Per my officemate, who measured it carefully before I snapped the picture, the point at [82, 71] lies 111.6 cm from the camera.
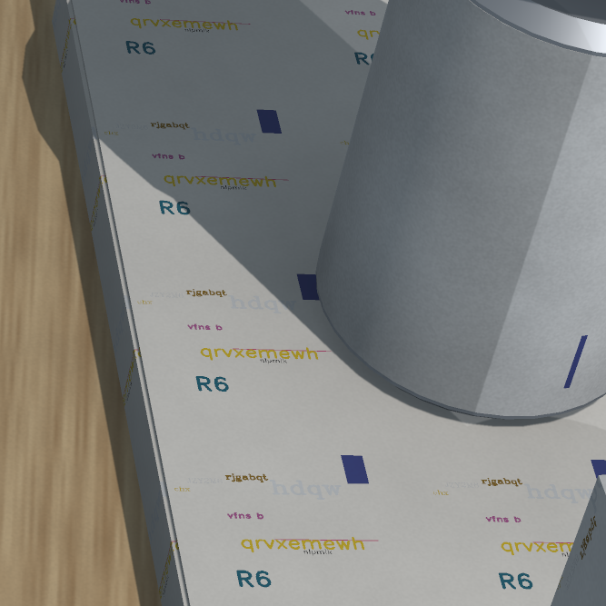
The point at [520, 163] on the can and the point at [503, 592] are 11.8 cm apart.
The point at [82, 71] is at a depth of 111.6 cm.
